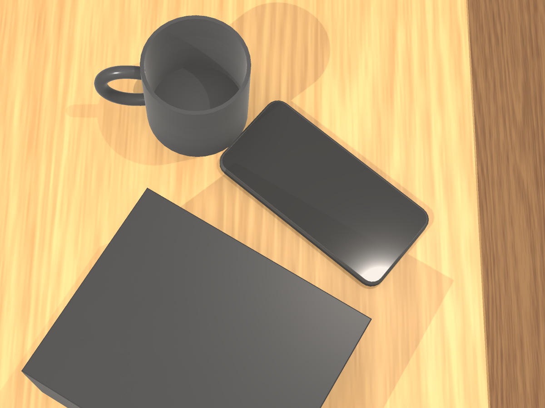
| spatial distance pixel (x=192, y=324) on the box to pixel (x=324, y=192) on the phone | 6.9 in |
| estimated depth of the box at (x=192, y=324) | 26.8 in |
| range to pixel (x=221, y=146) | 31.8 in |
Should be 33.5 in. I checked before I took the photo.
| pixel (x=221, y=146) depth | 33.5 in |
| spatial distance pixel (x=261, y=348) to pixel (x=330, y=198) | 6.8 in |
